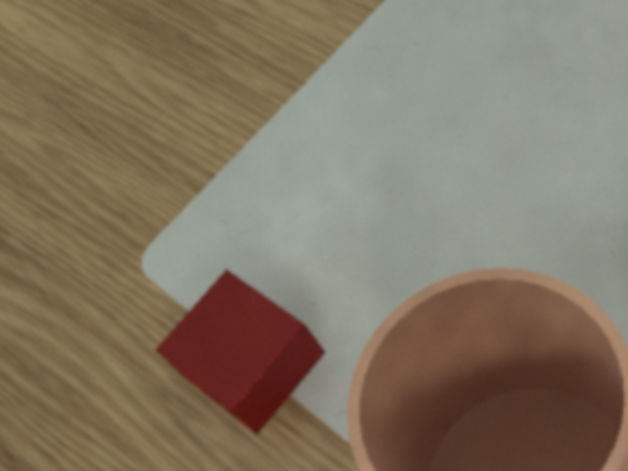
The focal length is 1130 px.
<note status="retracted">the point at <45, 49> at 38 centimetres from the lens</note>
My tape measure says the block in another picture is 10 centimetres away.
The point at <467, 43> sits 40.7 centimetres from the camera.
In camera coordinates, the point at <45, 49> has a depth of 47.1 centimetres.
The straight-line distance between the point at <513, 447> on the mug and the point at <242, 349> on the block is 8.7 centimetres.
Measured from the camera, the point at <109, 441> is 37.1 centimetres away.
